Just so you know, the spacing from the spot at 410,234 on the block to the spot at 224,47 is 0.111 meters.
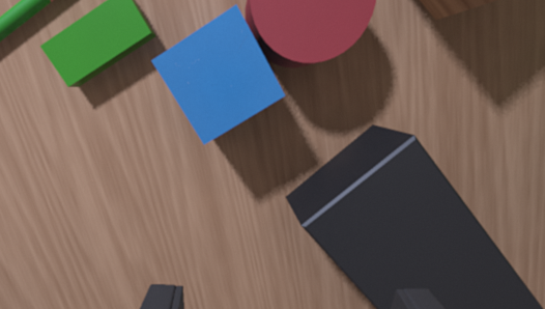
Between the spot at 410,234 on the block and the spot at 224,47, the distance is 0.111 meters.
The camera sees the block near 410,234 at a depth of 0.154 meters.
